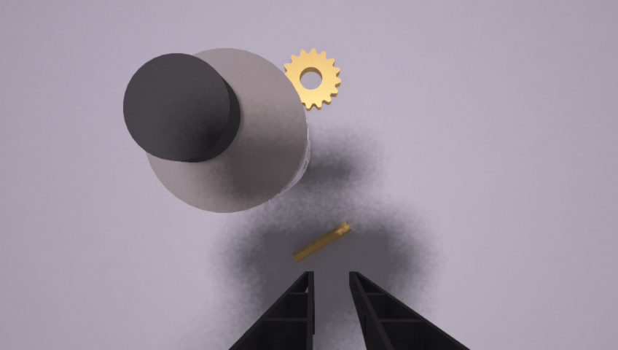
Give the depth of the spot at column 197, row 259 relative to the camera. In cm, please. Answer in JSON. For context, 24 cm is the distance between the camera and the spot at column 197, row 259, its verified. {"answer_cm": 24}
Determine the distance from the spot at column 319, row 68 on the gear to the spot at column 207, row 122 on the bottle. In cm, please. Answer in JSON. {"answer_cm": 15.6}
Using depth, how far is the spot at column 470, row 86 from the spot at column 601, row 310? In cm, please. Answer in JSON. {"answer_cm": 18.5}
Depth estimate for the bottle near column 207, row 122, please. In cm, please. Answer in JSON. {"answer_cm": 8.8}
